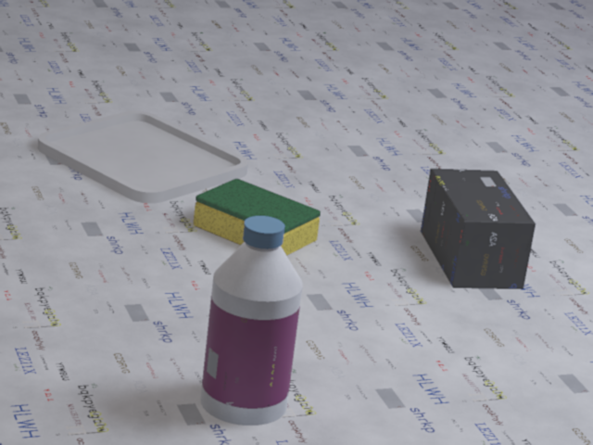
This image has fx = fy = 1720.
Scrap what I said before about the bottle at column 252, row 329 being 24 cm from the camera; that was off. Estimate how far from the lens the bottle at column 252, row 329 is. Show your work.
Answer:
Actual size ≈ 6.6 cm
Opposite edges: (209, 315), (296, 326)
Size in the image = sqrt((296 - 209)^2 + (326 - 315)^2) = 88 px
Distance = focal length * actual size / size in the image = 1720 * 6.6 / 88 = 129.0 cm
